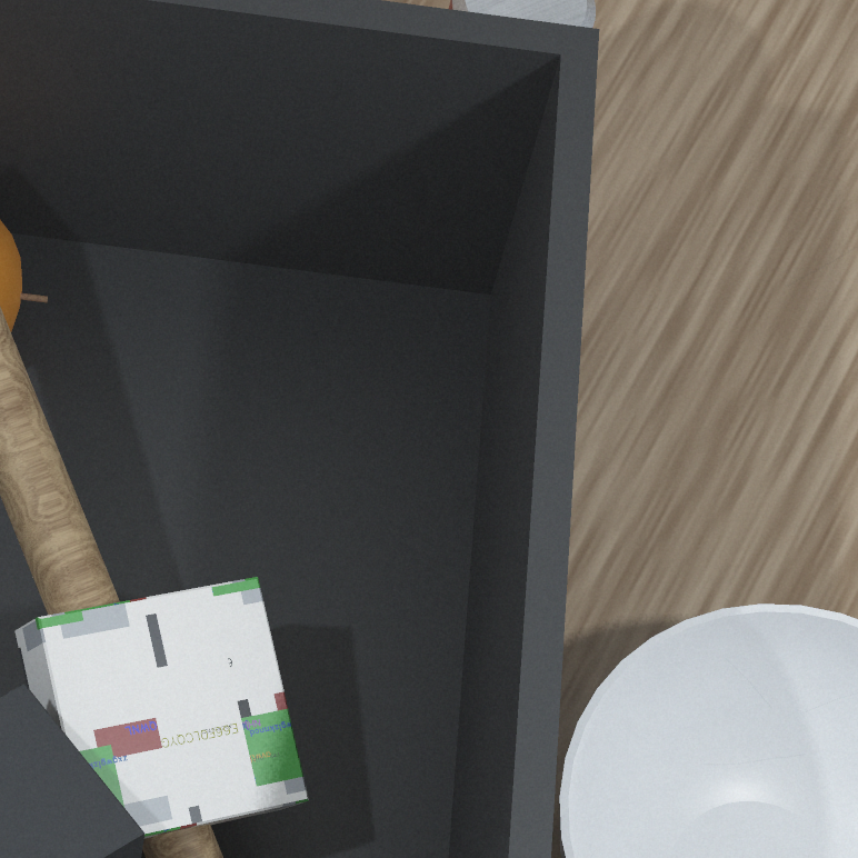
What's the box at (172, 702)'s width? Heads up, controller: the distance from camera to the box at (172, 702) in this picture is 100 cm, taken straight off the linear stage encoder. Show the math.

Depth = 100.0 cm (your figure)
Edges: (65, 733), (282, 686)
Size in pixels = √((282 - 65)² + (733 - 686)²) = 222 px
Focal length ≈ 3090 px
True size = depth × size in pixels / focal length = 100.0 × 222 / 3090 = 7.2 cm
